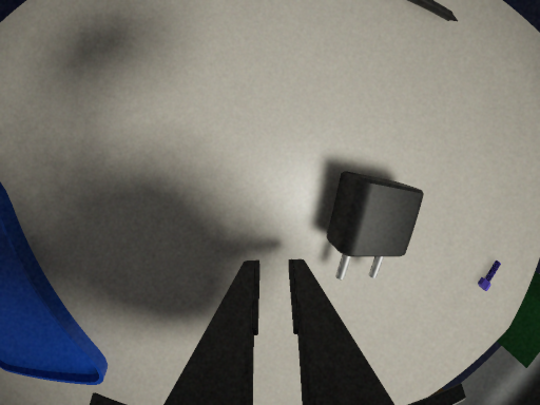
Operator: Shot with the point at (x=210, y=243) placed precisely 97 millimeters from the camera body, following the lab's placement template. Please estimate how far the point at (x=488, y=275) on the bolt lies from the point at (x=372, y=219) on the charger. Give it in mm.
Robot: 192 mm
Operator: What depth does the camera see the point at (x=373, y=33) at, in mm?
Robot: 83 mm
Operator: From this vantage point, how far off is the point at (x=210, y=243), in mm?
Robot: 97 mm
